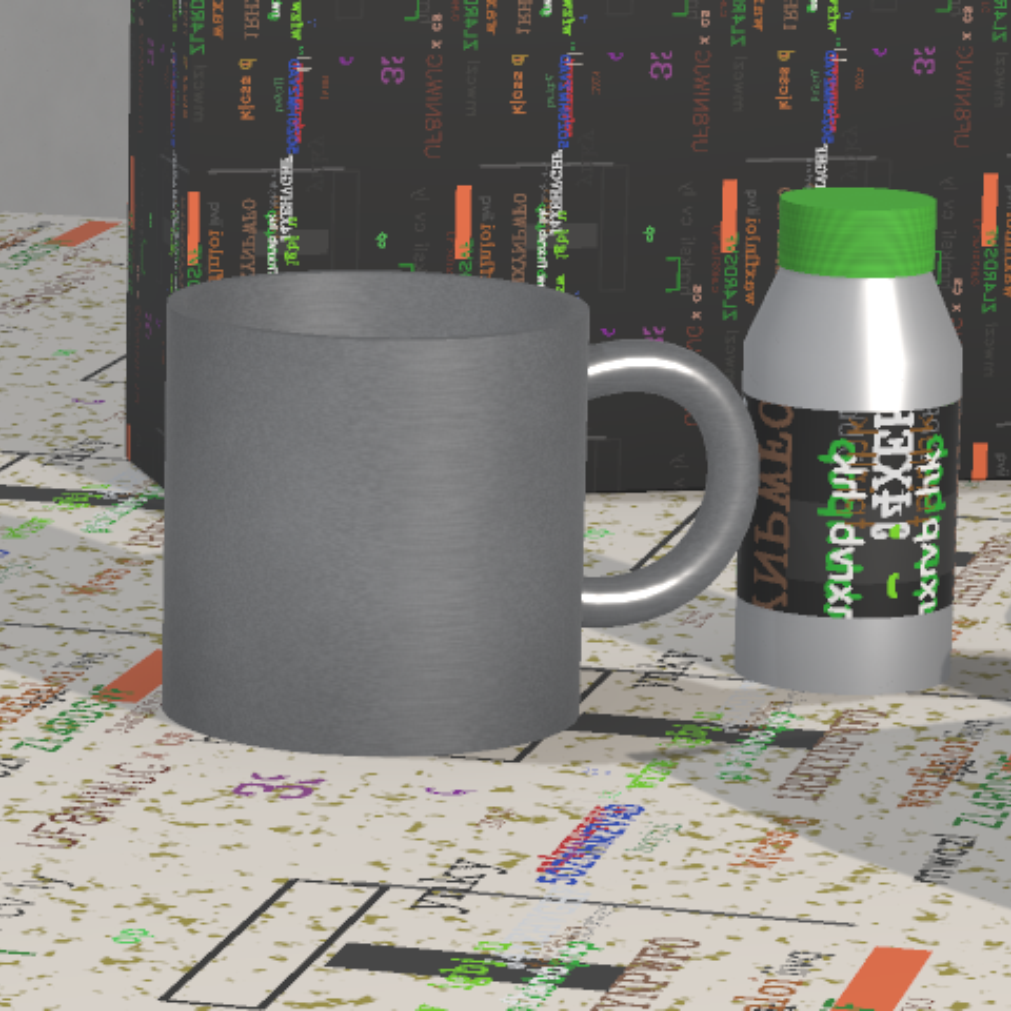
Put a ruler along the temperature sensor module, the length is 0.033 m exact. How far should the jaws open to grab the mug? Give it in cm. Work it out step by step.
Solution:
Distance from the camera ≈ 119.6 cm
Edges: (166, 510), (751, 517)
Size in pixels = √((751 - 166)² + (517 - 510)²) = 585 px
Focal length ≈ 6380 px
Real size = distance from the camera · size in pixels / focal length = 119.6 · 585 / 6380 = 11.0 cm
